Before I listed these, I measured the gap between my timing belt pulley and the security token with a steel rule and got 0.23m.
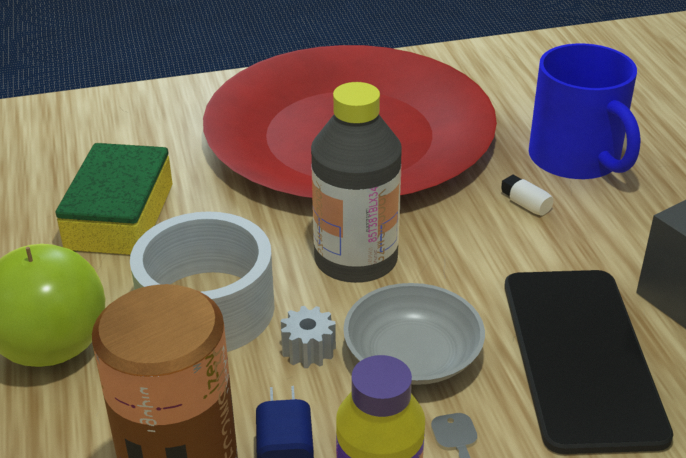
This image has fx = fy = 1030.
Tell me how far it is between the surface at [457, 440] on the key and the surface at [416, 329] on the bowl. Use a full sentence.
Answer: The direct distance between the surface at [457, 440] on the key and the surface at [416, 329] on the bowl works out to 0.1m.
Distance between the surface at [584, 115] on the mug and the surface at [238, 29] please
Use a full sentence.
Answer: As the crow flies, the surface at [584, 115] on the mug to the surface at [238, 29] is 1.84m.
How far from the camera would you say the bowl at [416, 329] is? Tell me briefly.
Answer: The scene depth at the bowl at [416, 329] is 0.68m.
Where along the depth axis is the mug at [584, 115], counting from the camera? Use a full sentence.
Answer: The range from the camera to the mug at [584, 115] is 0.79m.
